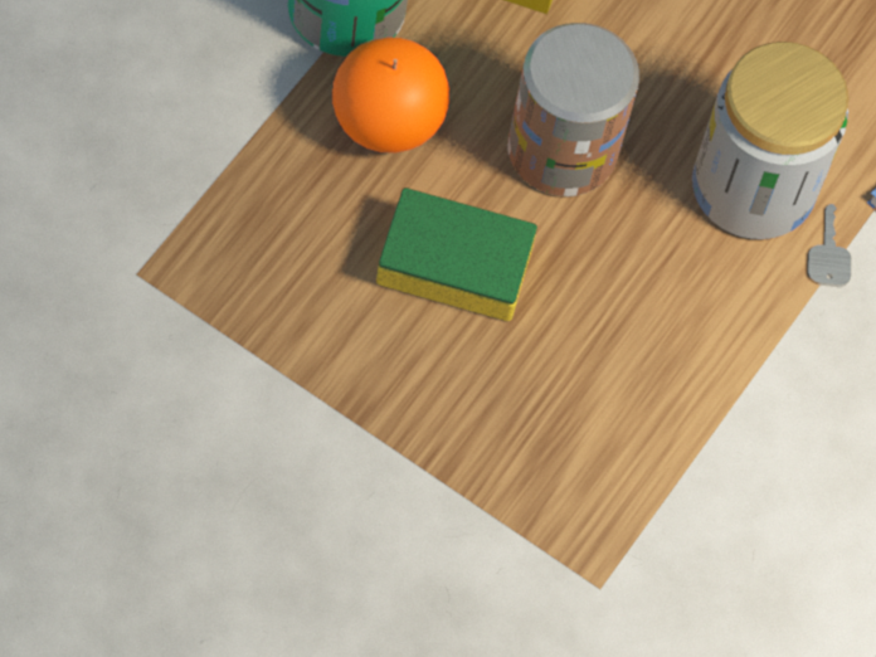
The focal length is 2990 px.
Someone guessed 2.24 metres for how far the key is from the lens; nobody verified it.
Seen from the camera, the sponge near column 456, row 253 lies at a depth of 1.94 metres.
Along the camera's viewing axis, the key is 1.97 metres out.
